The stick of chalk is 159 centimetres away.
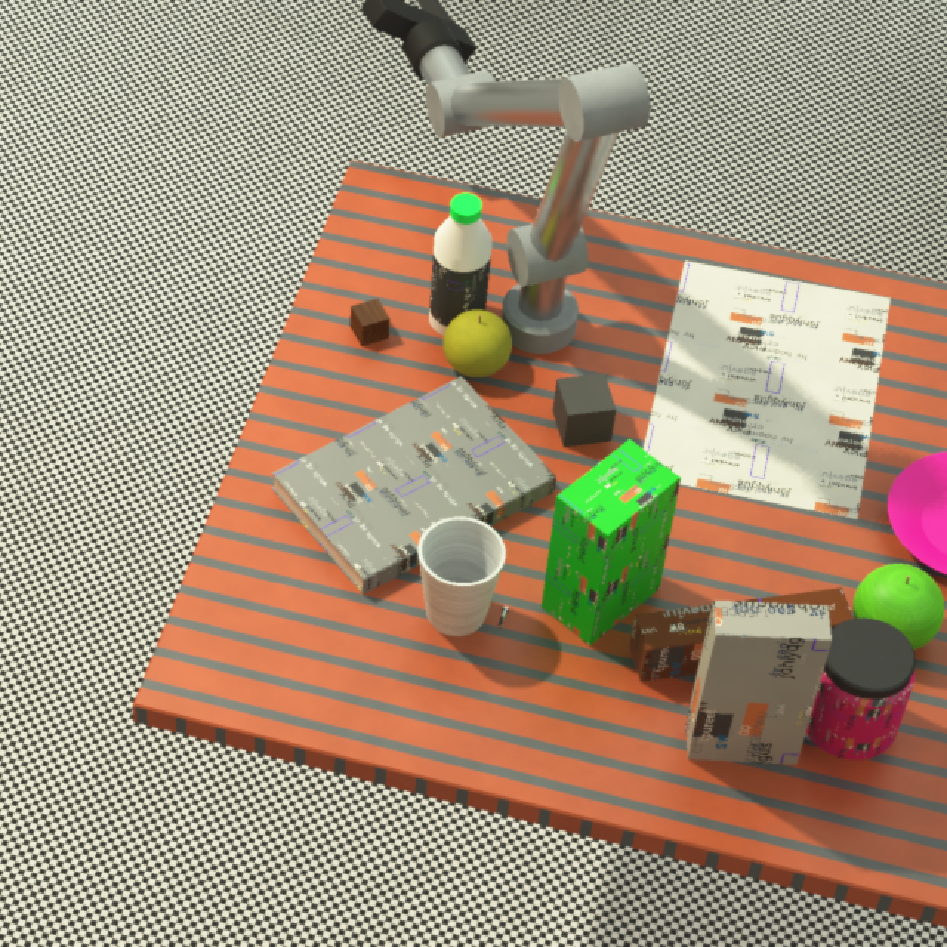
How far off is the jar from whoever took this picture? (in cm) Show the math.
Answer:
Actual span ≈ 12.6 cm
Endpoints: (846, 759), (881, 622)
Span in the image = √((881 - 846)² + (759 - 622)²) = 141 px
Focal length ≈ 2630 px
Depth = focal length × actual span / span in the image = 2630 × 12.6 / 141 = 235.0 cm
